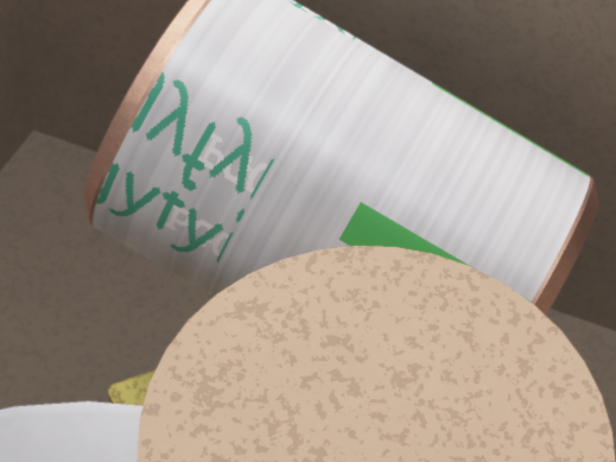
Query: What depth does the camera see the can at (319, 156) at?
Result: 38.9 cm
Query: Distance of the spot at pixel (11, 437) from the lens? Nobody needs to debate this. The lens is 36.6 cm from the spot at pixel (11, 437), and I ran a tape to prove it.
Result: 36.6 cm
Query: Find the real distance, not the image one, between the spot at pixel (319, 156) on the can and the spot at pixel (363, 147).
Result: 1 cm
